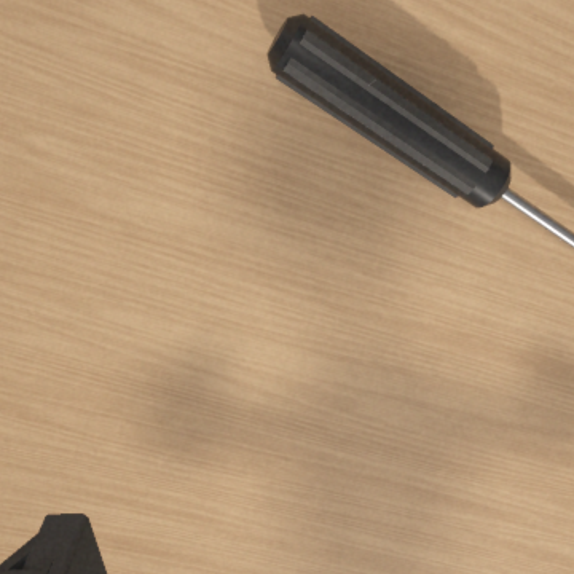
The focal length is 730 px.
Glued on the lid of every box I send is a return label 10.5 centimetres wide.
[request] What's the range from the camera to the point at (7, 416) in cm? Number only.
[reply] 27.8
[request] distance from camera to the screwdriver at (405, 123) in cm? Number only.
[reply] 20.1
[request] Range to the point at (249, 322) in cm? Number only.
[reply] 25.5
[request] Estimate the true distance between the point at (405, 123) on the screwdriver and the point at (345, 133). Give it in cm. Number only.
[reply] 2.5
